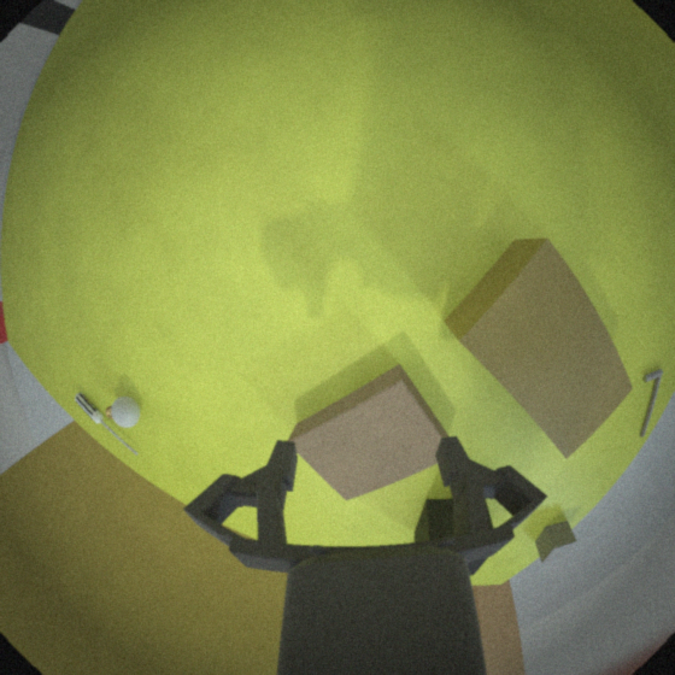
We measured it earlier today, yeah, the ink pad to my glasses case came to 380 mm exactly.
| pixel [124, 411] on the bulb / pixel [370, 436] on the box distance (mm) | 204 |
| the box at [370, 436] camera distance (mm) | 145 |
